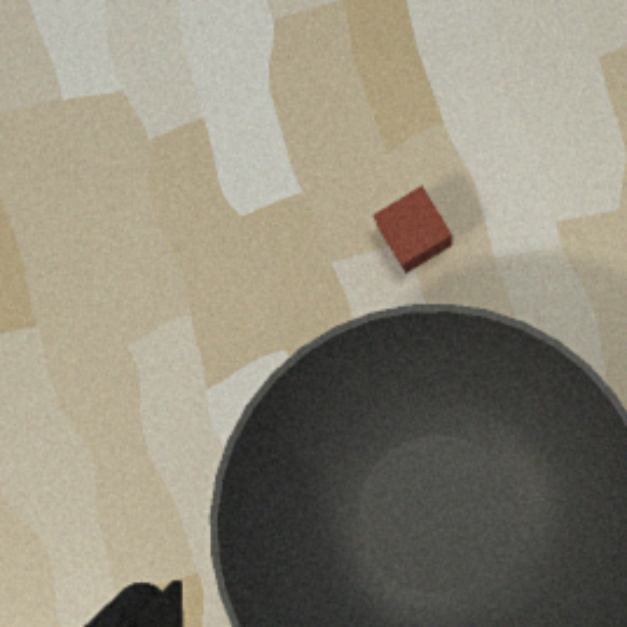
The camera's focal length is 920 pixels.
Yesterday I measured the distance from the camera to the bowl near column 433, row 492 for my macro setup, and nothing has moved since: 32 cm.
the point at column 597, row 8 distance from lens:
33.5 cm
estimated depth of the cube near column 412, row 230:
31.6 cm
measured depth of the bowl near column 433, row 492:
32 cm
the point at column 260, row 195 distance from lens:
34.6 cm
